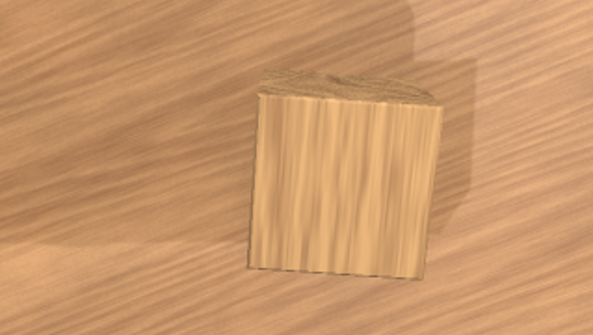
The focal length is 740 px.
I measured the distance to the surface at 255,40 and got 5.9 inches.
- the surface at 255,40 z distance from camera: 5.9 inches
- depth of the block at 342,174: 4.9 inches
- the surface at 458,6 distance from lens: 5.8 inches
